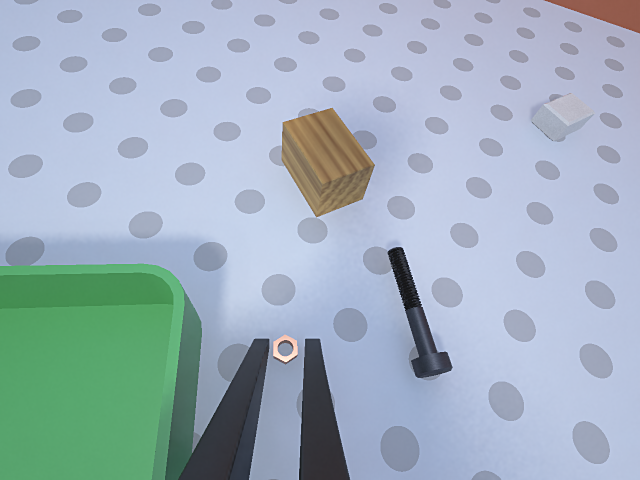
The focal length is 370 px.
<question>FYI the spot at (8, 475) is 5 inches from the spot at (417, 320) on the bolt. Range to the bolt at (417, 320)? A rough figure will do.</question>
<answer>5 inches.</answer>
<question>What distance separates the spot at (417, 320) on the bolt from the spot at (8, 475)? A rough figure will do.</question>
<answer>5 inches.</answer>
